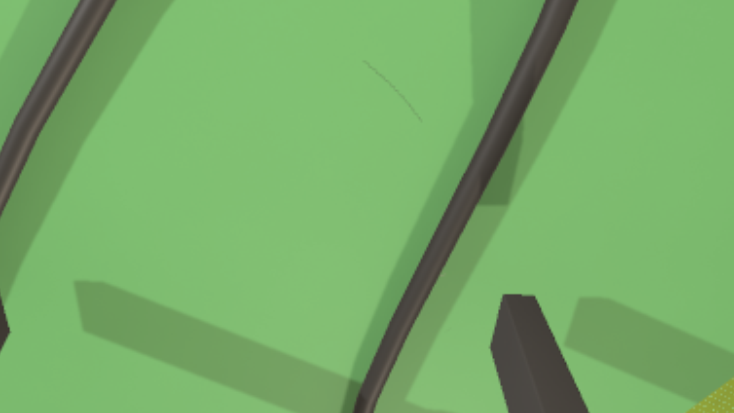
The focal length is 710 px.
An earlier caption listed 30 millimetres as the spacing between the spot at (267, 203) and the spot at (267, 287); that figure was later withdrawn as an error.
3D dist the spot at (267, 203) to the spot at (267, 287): 22 millimetres.
